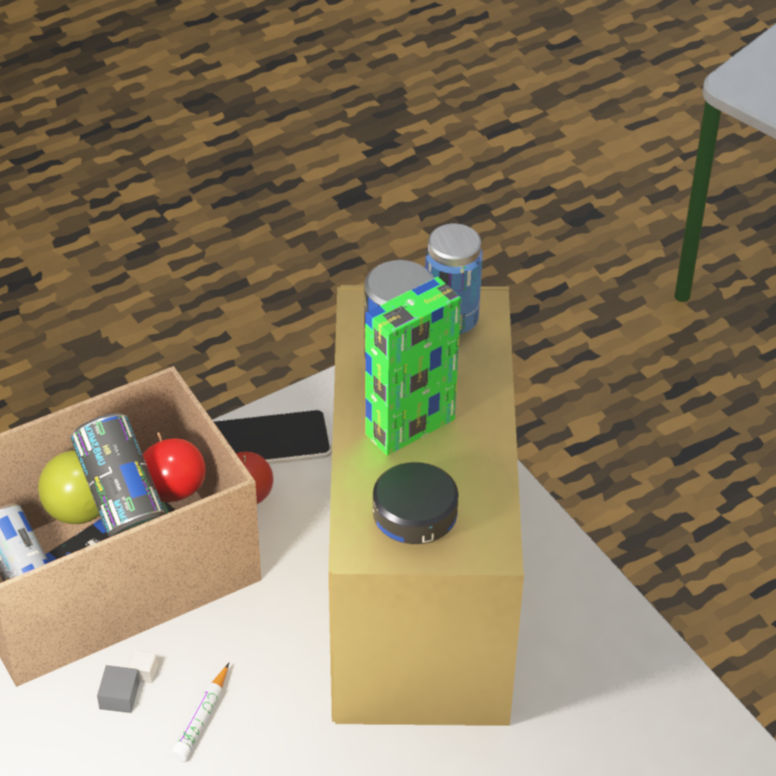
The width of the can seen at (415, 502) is 0.08 m.
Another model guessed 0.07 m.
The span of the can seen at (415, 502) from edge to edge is 0.08 m.
